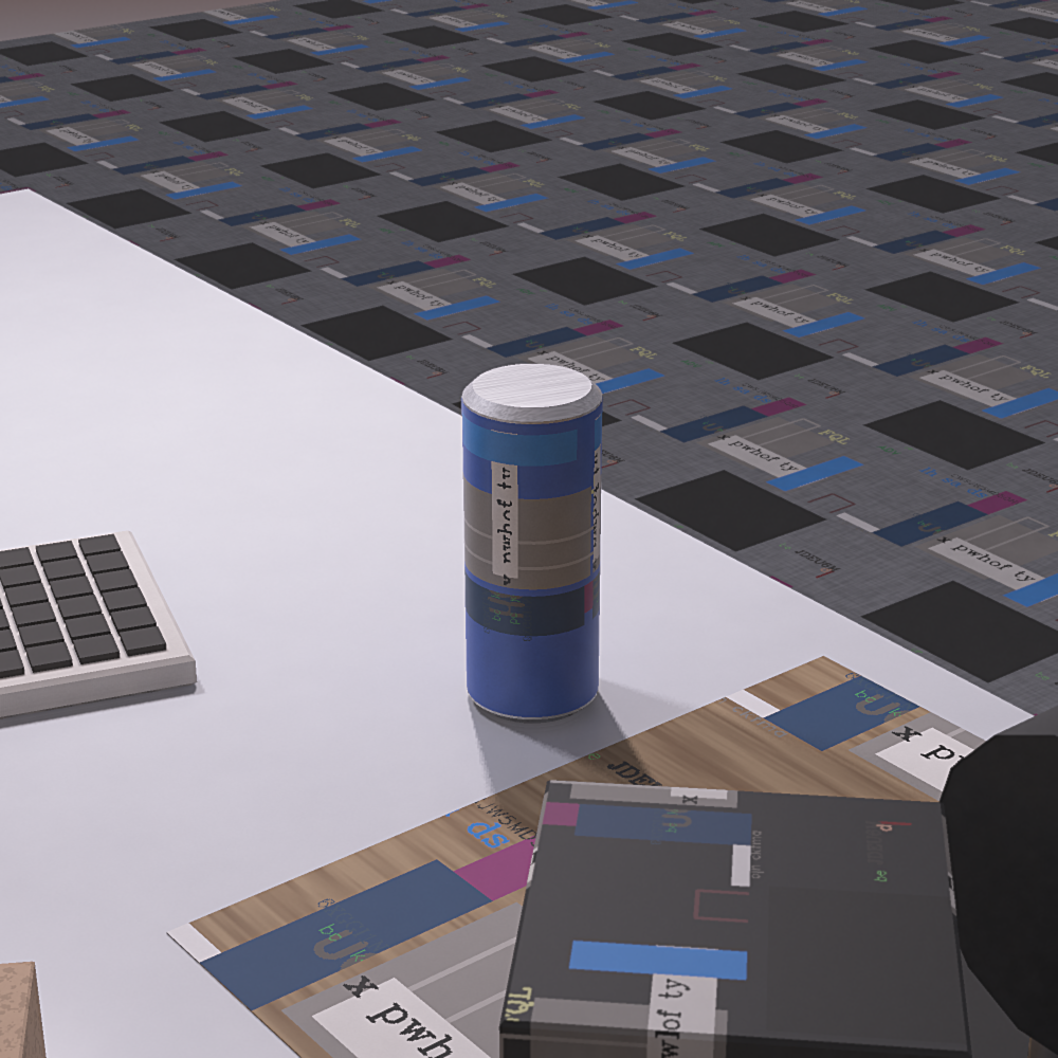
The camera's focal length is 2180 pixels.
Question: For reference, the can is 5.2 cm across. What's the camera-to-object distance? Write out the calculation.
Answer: True size = 5.2 cm (as stated)
Edges: (464, 543), (600, 543)
Apparent size = 600 - 464 = 136 px
Depth = focal length * true size / apparent size = 2180 * 5.2 / 136 = 83.4 cm
